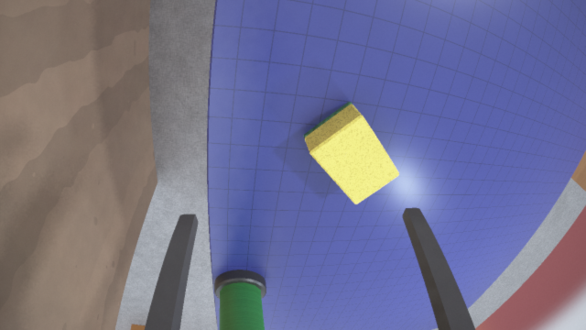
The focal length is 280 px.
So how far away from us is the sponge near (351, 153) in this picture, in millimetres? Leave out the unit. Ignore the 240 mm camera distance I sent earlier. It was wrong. 291
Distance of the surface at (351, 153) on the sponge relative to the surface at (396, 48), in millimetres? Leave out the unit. 124
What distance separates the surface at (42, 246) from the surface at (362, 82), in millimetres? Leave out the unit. 606
